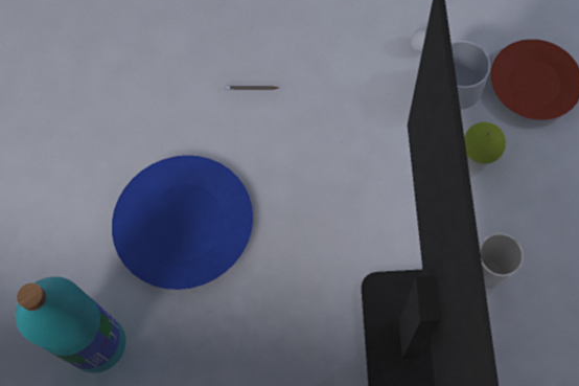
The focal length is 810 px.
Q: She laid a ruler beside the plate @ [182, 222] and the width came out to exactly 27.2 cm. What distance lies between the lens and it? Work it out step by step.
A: Physical size = 27.2 cm (as stated)
Endpoints: (112, 222), (252, 222)
Size in the image = 252 - 112 = 140 px
Distance = focal length * physical size / size in the image = 810 * 27.2 / 140 = 157.4 cm
